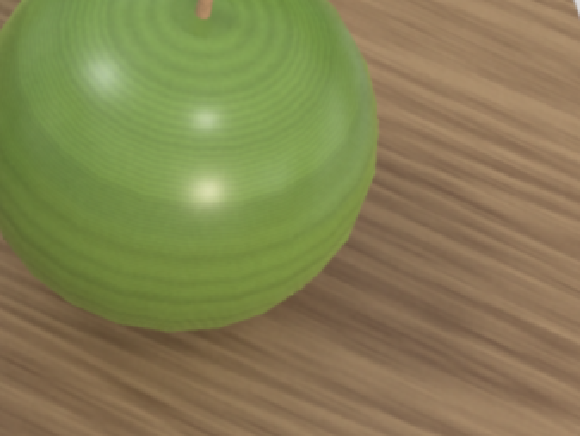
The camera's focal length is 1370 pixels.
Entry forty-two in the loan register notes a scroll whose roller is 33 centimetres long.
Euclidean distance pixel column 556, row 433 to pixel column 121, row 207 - 11 centimetres
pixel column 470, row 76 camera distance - 32 centimetres
